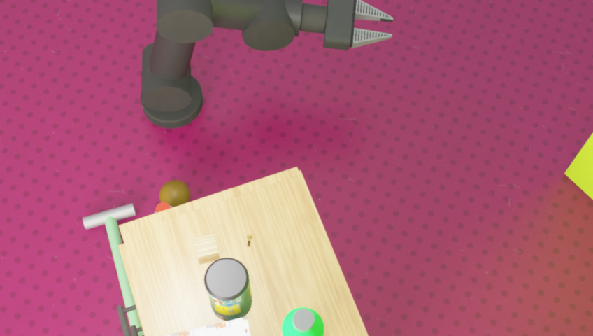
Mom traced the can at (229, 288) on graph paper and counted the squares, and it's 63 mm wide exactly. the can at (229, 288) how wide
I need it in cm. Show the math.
Actual size ≈ 6.3 cm (given)
There's nothing to calculate: the width is 6.3 cm.
